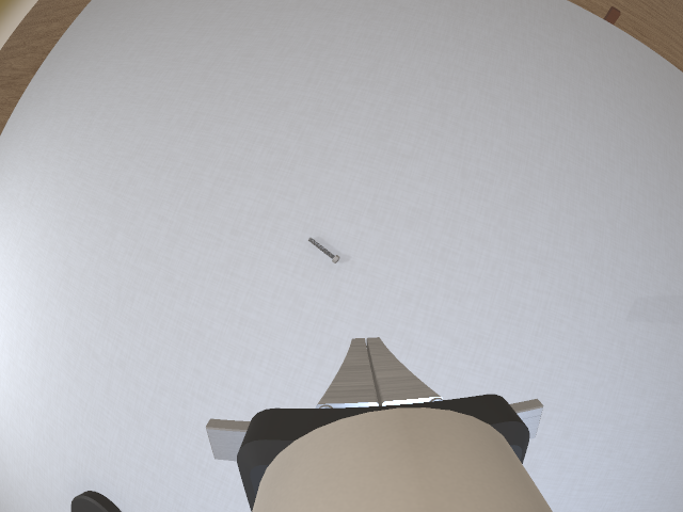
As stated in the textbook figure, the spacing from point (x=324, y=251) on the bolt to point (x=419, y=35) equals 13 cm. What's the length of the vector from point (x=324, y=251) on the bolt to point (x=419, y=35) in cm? 13 cm
